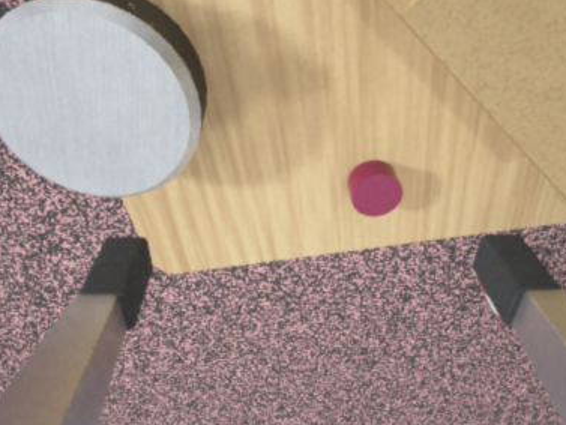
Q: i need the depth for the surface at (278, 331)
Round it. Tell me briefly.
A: Roughly 32 centimetres from the viewpoint.
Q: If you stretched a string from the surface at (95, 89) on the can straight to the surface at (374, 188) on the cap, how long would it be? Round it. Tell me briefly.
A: About 14 centimetres.
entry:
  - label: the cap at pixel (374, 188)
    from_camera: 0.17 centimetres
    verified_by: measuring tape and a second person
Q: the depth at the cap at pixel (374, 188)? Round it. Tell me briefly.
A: About 23 centimetres, going by the photo. Is 0.17 centimetres a typo?
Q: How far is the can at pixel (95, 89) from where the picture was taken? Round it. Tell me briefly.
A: Roughly 17 centimetres.
